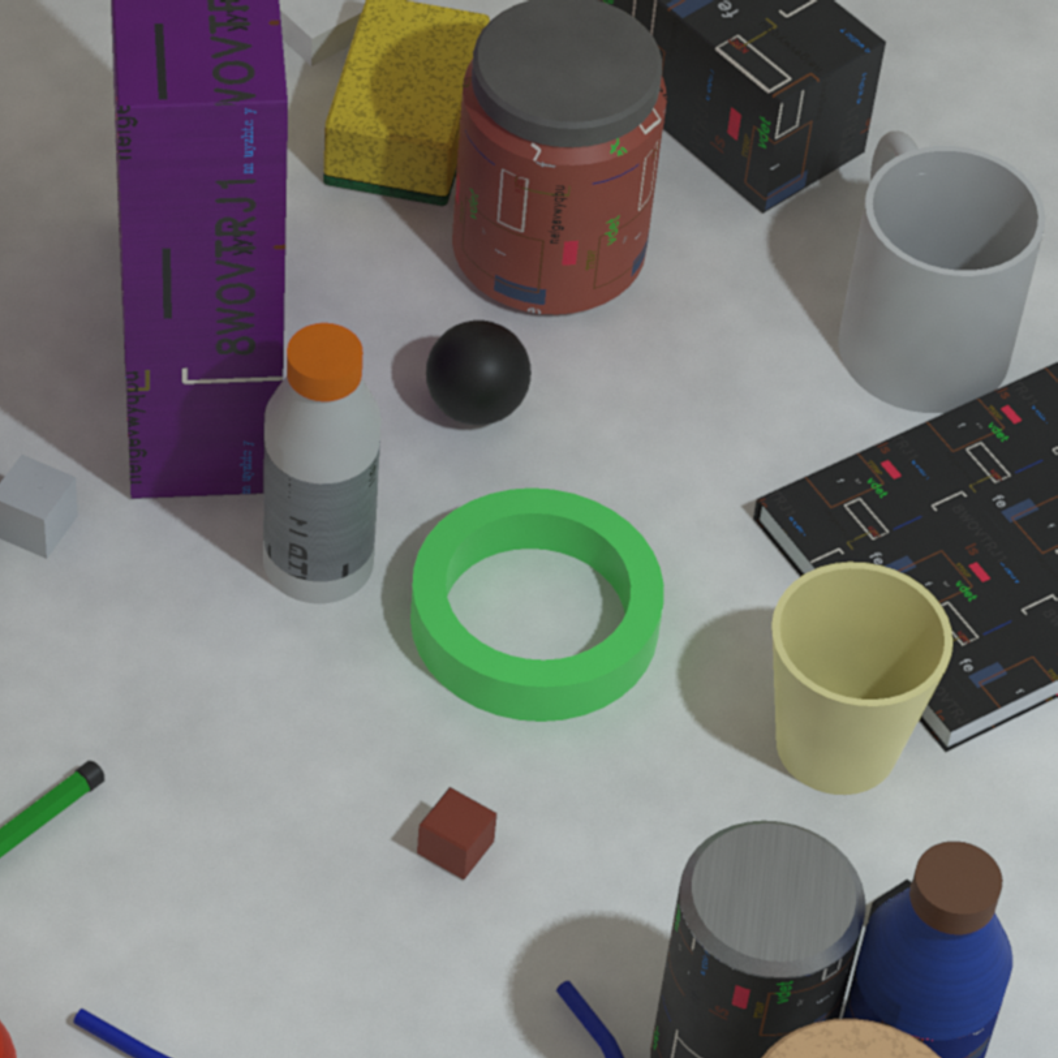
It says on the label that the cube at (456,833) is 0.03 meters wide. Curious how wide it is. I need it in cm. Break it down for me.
True size = 3.0 cm (as stated)
No estimate is needed, so the answer is 3.0 cm.
